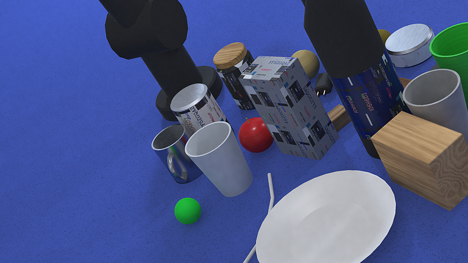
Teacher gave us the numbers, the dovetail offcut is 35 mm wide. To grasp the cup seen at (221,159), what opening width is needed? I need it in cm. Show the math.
Distance from the camera ≈ 117.6 cm
Endpoints: (205, 175), (238, 144)
Apparent size = √((238 − 205)² + (175 − 144)²) = 45 px
Focal length ≈ 750 px
Physical size = distance from the camera × apparent size / focal length = 117.6 × 45 / 750 = 7.1 cm
